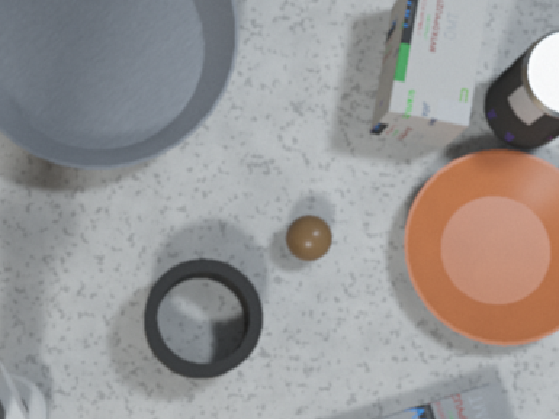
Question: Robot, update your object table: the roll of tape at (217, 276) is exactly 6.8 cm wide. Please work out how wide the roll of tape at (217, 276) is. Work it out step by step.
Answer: True span = 6.8 cm, as given
No estimate is needed, so the answer is 6.8 cm.
